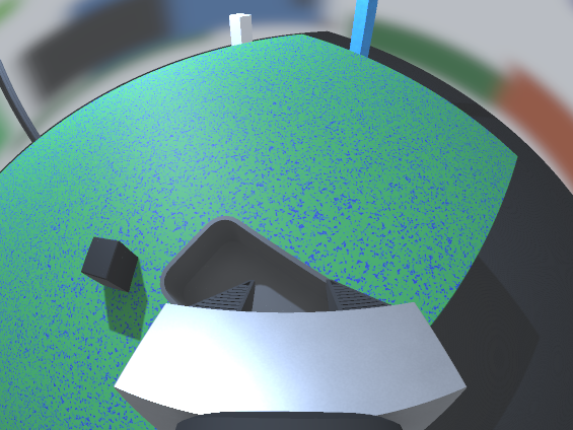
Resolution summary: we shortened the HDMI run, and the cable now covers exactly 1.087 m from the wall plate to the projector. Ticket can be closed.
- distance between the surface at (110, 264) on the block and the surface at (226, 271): 0.16 m
